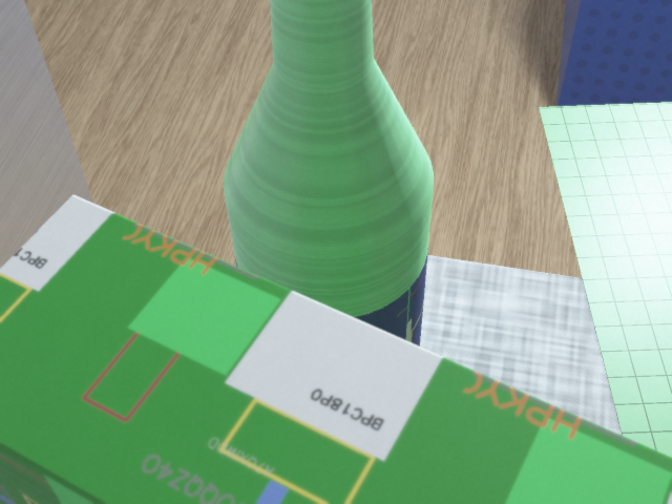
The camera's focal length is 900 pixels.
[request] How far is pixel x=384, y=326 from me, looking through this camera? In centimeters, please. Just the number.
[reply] 34.4
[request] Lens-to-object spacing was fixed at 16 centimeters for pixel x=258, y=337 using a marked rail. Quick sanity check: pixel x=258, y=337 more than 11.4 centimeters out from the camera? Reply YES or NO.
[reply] YES.
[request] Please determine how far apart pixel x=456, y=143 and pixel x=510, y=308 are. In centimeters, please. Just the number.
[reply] 132.5
